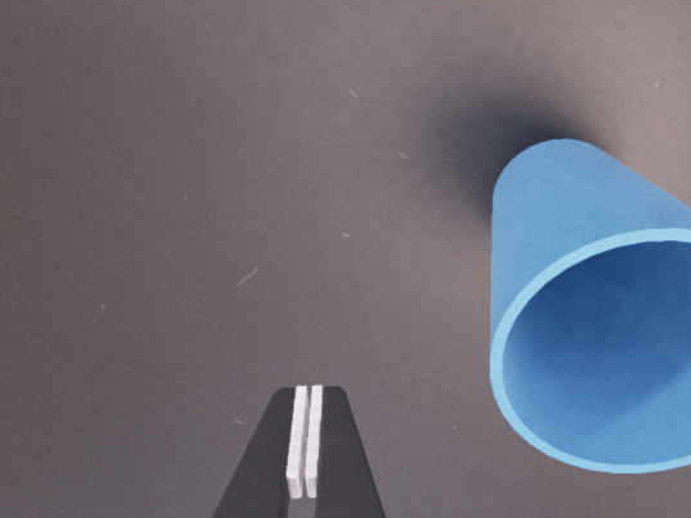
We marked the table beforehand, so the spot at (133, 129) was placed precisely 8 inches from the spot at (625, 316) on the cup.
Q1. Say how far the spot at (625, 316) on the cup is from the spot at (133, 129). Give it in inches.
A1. 8

